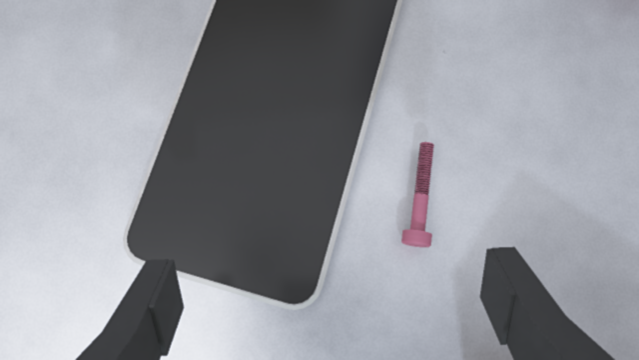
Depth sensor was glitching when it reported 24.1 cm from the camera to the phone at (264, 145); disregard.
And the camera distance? Estimated at 19.2 cm.
